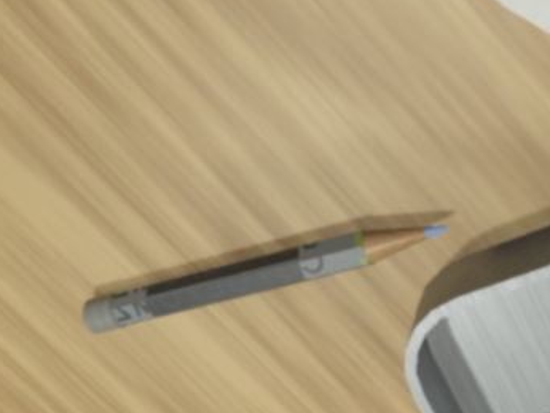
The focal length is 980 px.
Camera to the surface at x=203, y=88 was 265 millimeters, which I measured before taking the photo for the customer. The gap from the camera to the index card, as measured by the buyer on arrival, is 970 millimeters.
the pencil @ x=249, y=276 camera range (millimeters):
274
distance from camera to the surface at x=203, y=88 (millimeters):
265
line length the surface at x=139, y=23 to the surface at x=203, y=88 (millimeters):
23
